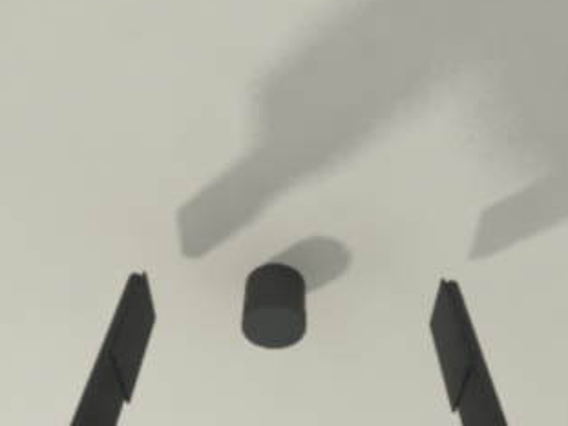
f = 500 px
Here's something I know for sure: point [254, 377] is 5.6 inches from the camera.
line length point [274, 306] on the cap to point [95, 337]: 2.2 inches
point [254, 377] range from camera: 5.6 inches
